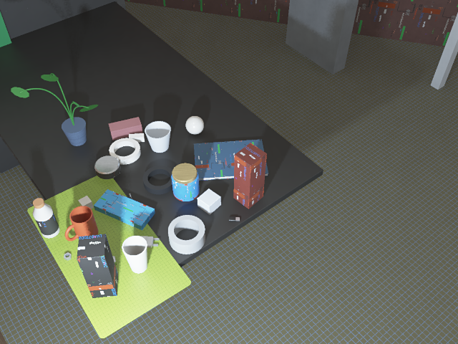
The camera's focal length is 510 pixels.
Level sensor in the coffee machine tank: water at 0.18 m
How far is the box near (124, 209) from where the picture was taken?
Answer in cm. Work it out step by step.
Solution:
Actual size ≈ 7.8 cm
Edge pixels: (119, 220), (128, 198)
Apparent size = sqrt((128 - 119)^2 + (220 - 198)^2) = 24 px
Depth = focal length * actual size / apparent size = 510 * 7.8 / 24 = 165.8 cm
